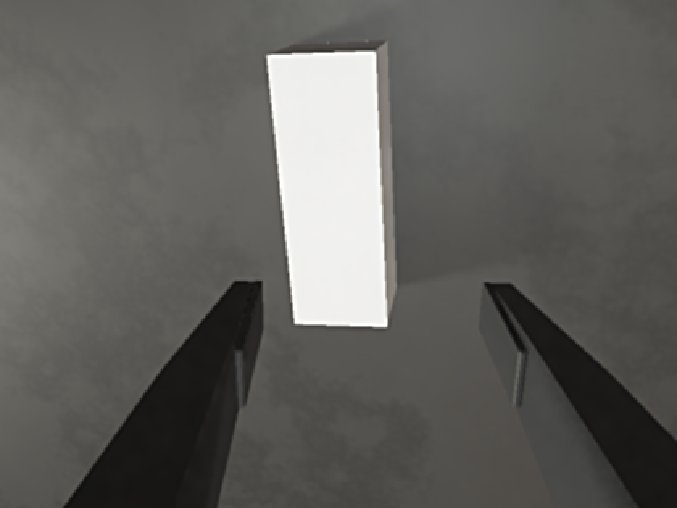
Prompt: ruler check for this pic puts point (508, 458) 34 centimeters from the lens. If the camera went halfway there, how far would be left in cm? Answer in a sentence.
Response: Going by the figure you gave, it's 17 centimeters.

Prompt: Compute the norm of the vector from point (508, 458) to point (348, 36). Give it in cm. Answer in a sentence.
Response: The Euclidean distance from point (508, 458) to point (348, 36) measures 23 centimeters.

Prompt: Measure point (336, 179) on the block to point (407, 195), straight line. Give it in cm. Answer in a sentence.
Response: Measured point to point, point (336, 179) on the block and point (407, 195) are 4.9 centimeters apart.

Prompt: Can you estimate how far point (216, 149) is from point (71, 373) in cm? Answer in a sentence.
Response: Measured point to point, point (71, 373) and point (216, 149) are 16.8 centimeters apart.

